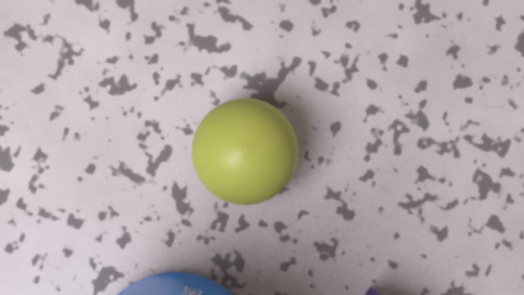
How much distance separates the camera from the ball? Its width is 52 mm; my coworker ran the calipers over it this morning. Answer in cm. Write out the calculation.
True size ≈ 5.2 cm (as stated)
Edges: (191, 147), (298, 155)
Apparent size = √((298 − 191)² + (155 − 147)²) = 107 px
Focal length ≈ 760 px
Depth = focal length × true size ÷ apparent size = 760 × 5.2 ÷ 107 = 36.9 cm
